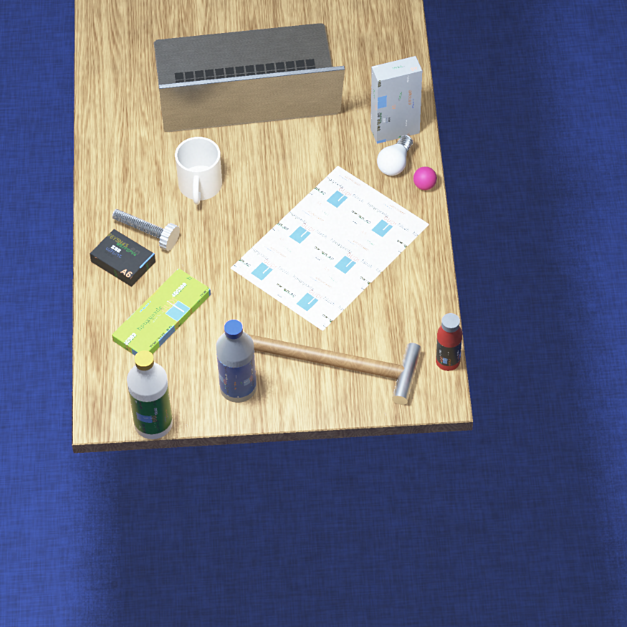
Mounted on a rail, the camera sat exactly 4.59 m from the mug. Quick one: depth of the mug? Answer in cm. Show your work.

Depth = 459.0 cm (as stated)
Answer: 459.0 cm
